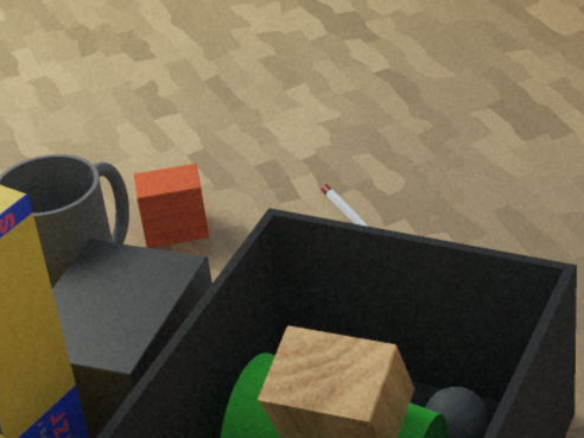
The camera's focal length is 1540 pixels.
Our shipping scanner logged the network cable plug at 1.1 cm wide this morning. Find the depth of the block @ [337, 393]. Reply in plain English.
Along the camera's viewing axis, the block @ [337, 393] is 82.3 cm out.

